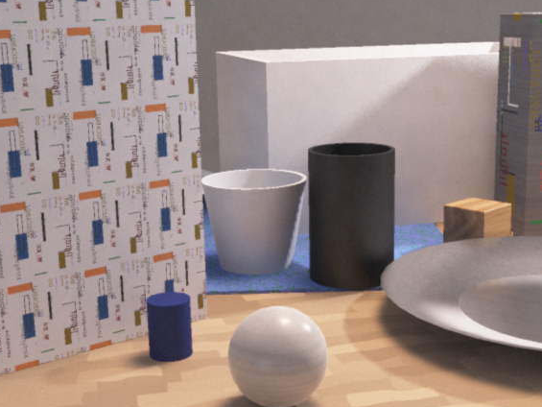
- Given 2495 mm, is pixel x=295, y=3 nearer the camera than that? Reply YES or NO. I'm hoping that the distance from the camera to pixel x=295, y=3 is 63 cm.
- NO.
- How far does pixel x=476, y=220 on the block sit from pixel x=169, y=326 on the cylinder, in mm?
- 325 mm.
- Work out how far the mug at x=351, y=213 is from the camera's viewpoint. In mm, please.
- 666 mm.
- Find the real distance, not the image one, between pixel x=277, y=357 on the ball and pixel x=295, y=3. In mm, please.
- 3788 mm.
